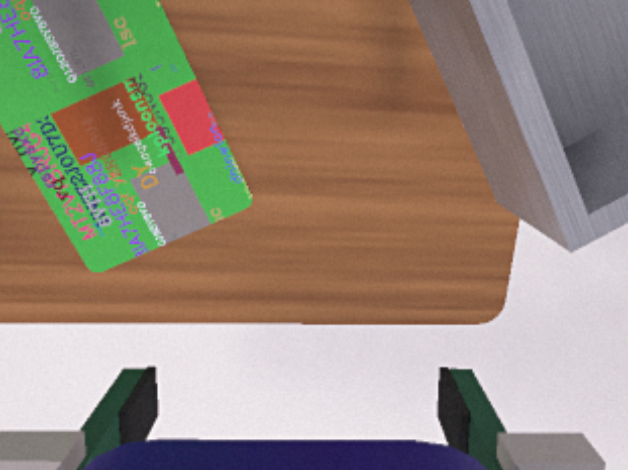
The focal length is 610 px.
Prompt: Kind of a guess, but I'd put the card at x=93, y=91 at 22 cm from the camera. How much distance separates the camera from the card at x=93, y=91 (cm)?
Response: 17

